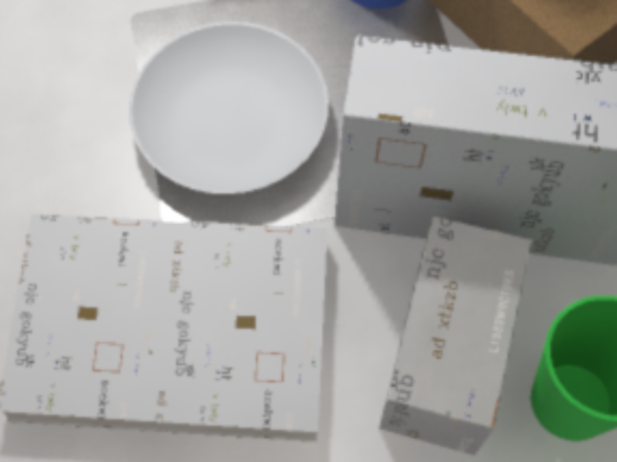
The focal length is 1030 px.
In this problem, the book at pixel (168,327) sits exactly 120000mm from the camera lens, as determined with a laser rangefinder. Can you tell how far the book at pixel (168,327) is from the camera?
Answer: Roughly 750mm. The 120000mm figure must have the wrong number or unit.
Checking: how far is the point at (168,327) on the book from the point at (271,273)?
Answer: roughly 86mm
